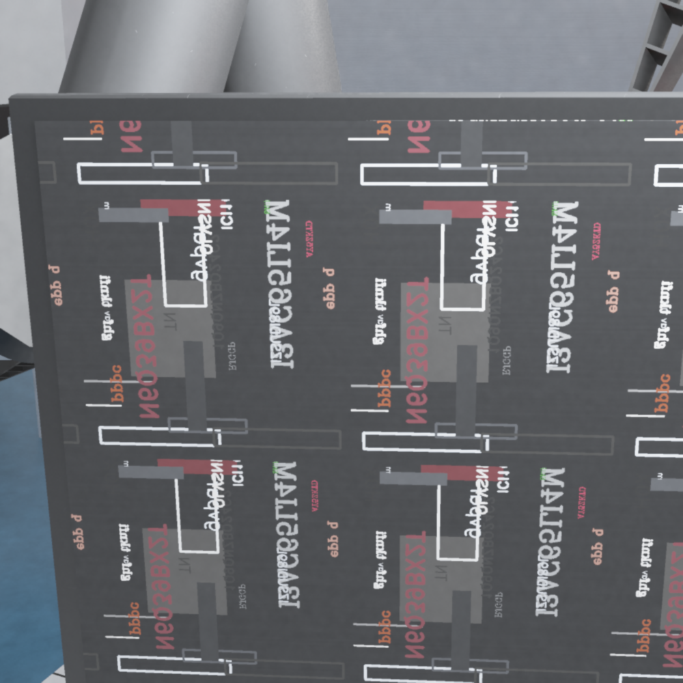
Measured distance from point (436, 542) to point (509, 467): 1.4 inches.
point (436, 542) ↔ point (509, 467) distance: 1.4 inches.
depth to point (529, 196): 14 inches.
